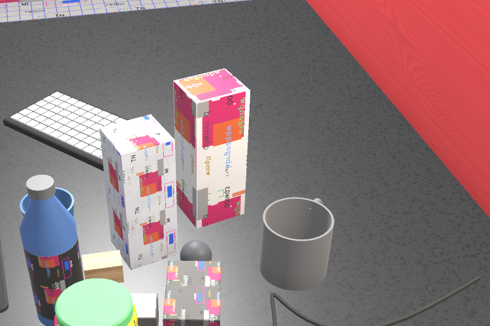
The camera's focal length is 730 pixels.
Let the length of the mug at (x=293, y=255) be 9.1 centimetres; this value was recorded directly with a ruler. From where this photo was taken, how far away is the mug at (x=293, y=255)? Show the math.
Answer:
Actual size ≈ 9.1 cm (from the question)
Opposite edges: (293, 290), (300, 197)
Size in pixels = √((300 − 293)² + (290 − 197)²) = 93 px
Depth = focal length × actual size / size in pixels = 730 × 9.1 / 93 = 71.4 cm
